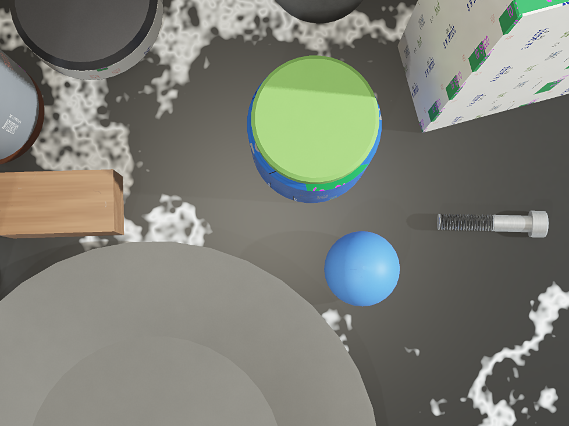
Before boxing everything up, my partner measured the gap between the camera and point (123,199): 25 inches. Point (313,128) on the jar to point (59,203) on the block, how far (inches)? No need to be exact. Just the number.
6

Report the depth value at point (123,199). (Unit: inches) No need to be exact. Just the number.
25

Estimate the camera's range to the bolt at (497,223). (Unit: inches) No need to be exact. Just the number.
24

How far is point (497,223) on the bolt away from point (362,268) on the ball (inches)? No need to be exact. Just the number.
4

